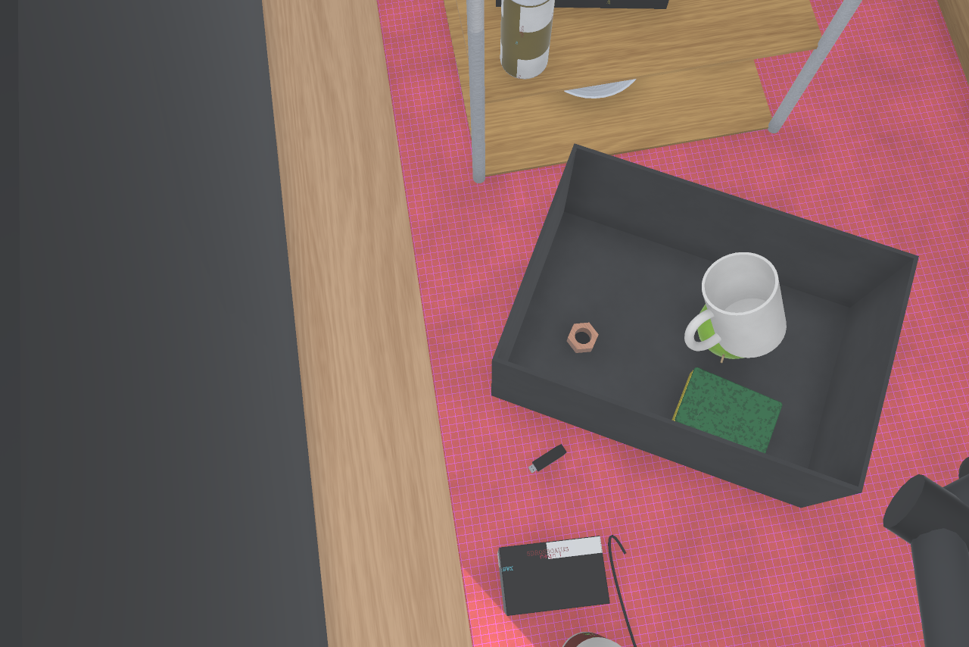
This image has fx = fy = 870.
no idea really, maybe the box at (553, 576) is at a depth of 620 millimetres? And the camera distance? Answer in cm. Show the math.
True span ≈ 9.9 cm
Opposite edges: (500, 582), (604, 569)
Span in pixels = √((604 − 500)² + (582 − 569)²) = 105 px
Distance = focal length × true span / span in pixels = 870 × 9.9 / 105 = 82.0 cm
